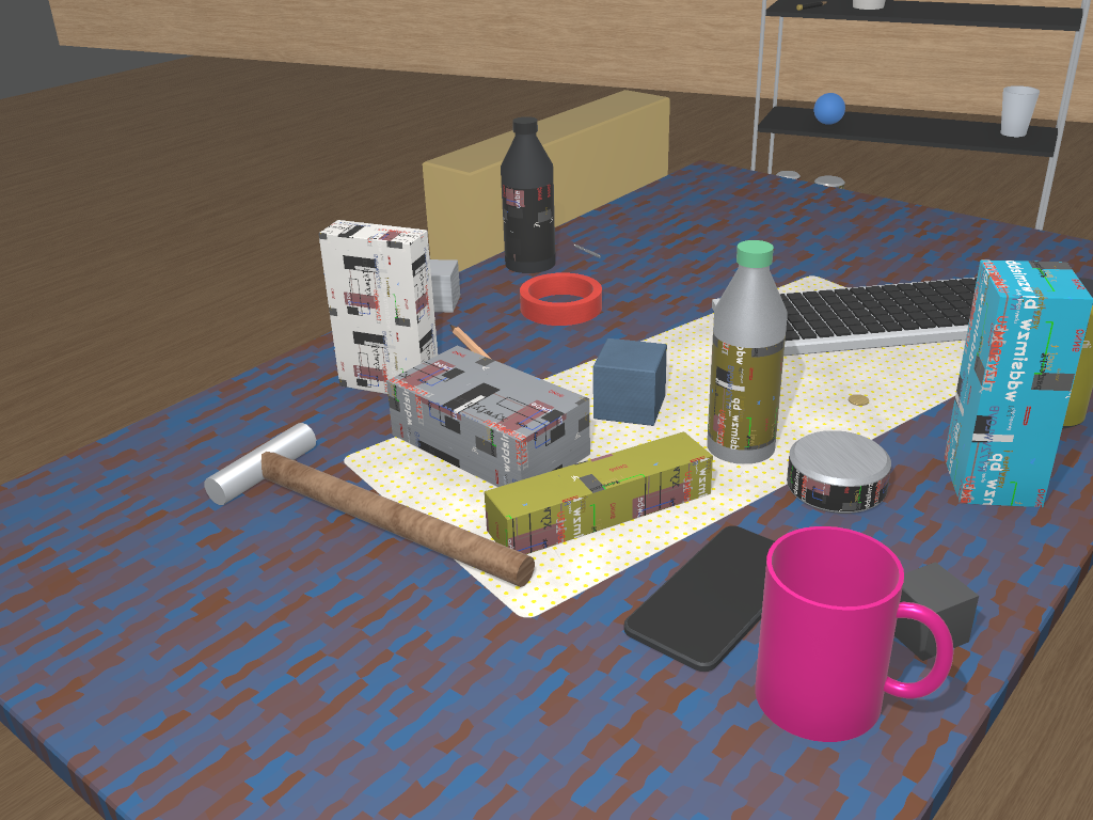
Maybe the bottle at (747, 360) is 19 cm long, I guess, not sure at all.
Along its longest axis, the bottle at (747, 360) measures 20 cm.
